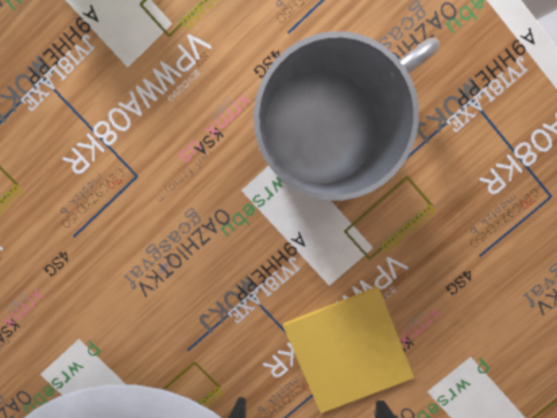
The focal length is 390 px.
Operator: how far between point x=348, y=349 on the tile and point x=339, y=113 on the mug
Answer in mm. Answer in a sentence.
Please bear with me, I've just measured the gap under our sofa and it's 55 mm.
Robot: As the crow flies, point x=348, y=349 on the tile to point x=339, y=113 on the mug is 187 millimetres.
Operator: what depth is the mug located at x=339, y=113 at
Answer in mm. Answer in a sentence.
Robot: Relative to the camera, the mug located at x=339, y=113 sits at a depth of 289 millimetres.
